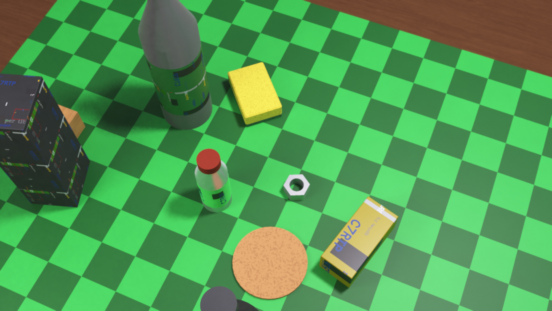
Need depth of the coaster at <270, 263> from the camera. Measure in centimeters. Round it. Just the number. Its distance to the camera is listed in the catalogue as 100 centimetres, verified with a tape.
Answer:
100
